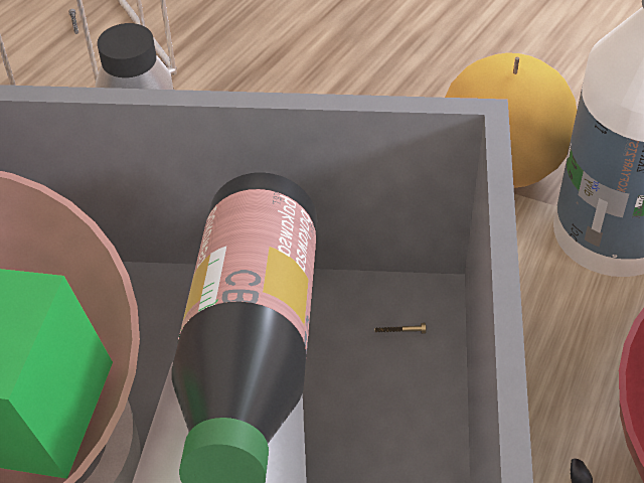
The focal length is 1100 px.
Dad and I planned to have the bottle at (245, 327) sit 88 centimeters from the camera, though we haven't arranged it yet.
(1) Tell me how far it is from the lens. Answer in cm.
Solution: The depth of the bottle at (245, 327) is 40.7 cm.
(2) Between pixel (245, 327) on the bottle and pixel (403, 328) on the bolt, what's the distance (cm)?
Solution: A straight line from pixel (245, 327) on the bottle to pixel (403, 328) on the bolt would be 17.5 cm long.
